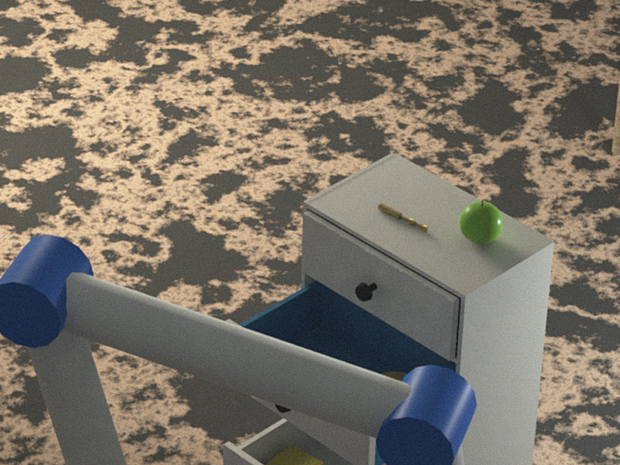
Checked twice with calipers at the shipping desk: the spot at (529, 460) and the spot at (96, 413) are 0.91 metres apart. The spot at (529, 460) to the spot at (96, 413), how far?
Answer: 0.91 metres
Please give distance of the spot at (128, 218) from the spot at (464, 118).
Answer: 0.91 metres
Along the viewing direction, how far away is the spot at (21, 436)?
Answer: 4.84 metres
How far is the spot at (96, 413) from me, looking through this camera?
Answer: 4 metres
